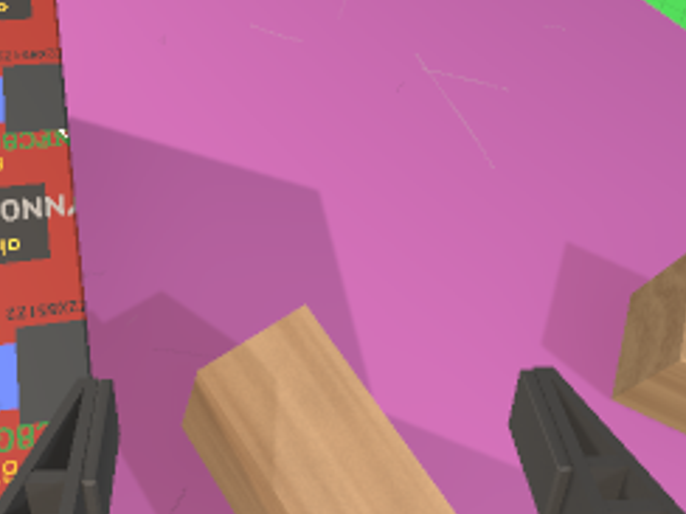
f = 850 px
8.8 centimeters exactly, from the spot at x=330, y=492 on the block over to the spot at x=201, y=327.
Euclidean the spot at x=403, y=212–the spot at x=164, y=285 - 9.5 centimeters
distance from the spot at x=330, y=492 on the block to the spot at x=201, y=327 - 8.8 centimeters
